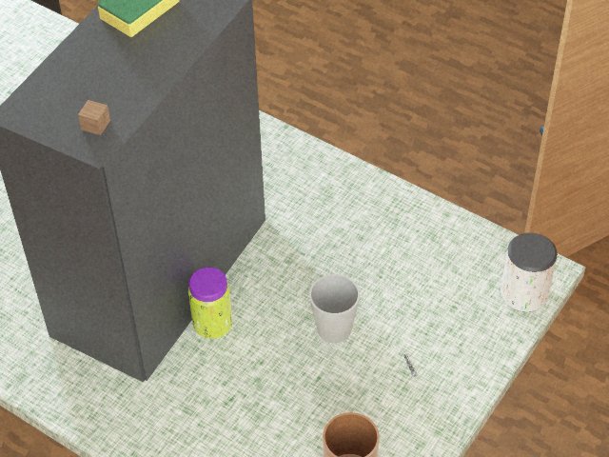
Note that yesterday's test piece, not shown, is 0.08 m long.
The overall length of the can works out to 0.12 m.
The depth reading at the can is 1.93 m.
